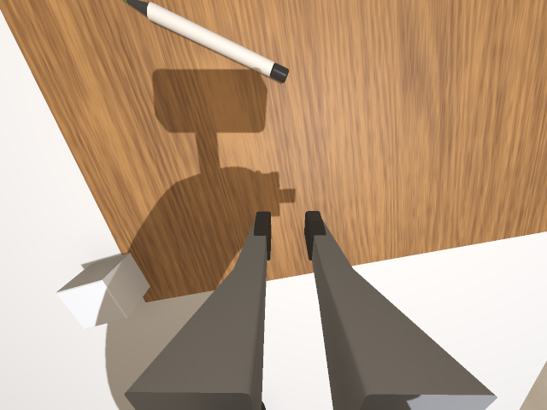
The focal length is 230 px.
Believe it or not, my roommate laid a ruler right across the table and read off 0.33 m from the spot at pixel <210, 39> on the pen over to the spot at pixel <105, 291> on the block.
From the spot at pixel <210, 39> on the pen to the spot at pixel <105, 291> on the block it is 0.33 m.
